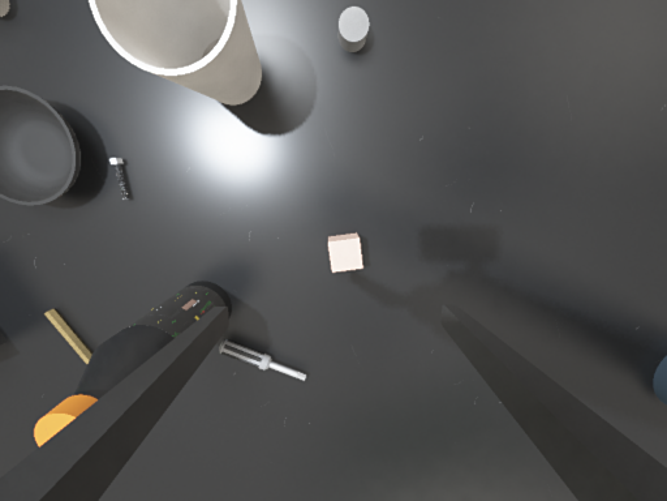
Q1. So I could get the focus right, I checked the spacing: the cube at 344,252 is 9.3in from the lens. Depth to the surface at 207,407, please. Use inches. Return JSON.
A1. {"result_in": 11.8}

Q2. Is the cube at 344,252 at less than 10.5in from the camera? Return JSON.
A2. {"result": true}

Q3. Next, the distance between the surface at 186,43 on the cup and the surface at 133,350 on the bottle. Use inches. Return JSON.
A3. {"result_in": 8.3}

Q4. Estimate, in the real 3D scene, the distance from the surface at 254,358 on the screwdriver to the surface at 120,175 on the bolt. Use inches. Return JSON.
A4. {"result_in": 7.9}

